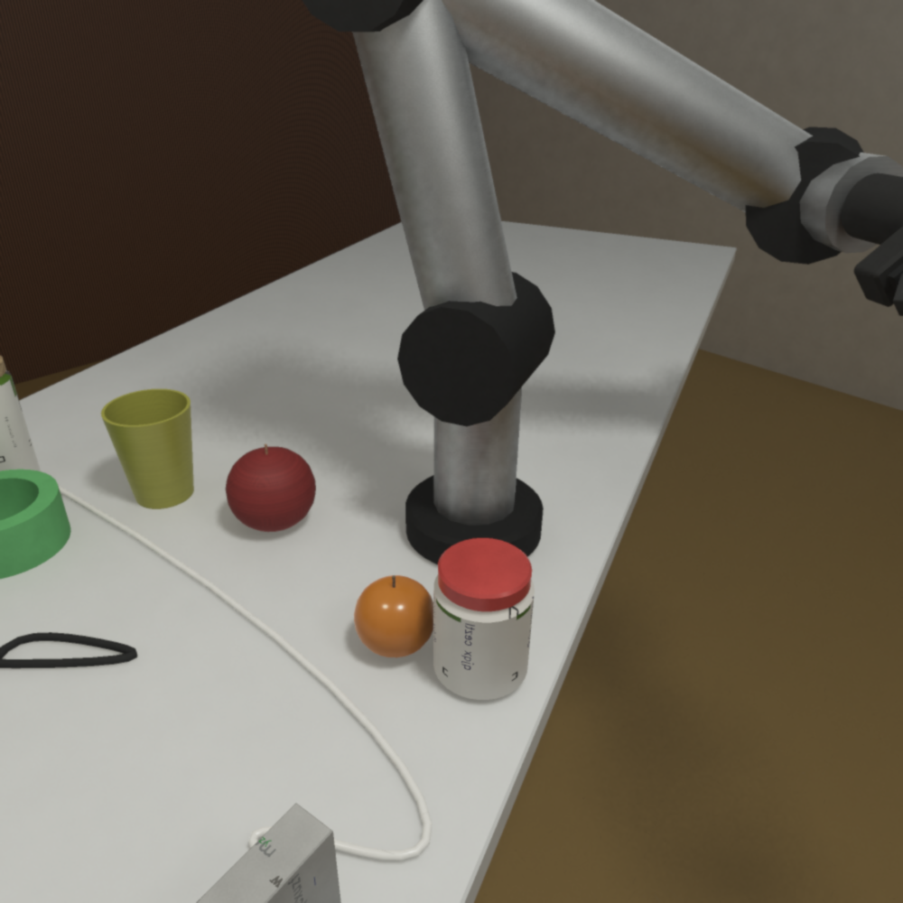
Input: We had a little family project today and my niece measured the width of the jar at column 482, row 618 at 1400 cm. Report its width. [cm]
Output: I think there's been a mix-up: it looks like 6.8 cm, not 1400 cm.
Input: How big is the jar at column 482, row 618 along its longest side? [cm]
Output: It comes to about 11.4 cm.
